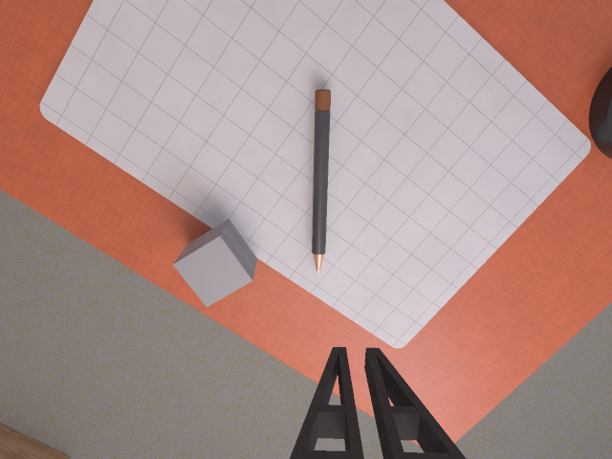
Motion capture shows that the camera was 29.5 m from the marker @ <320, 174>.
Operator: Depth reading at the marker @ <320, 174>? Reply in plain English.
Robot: 29.5 m can't be right. It looks like about 29.5 cm.
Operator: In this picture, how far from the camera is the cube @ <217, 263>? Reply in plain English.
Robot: Depth: 28.3 cm.
